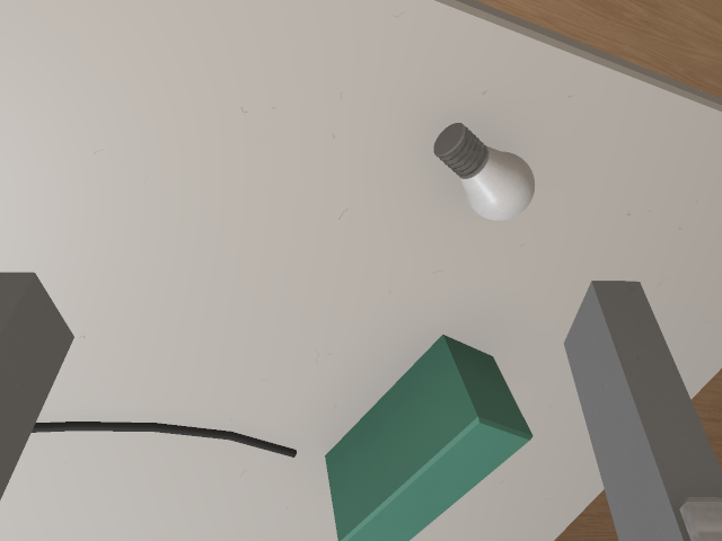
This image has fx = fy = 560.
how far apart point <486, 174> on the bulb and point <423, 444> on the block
approx. 12.2 cm
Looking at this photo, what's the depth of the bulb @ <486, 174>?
approx. 19 cm
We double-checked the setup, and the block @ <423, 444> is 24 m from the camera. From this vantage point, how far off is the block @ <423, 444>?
I think there's been a mix-up: it looks like 24.4 cm, not 24 m.
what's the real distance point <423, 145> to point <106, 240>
approx. 11.8 cm
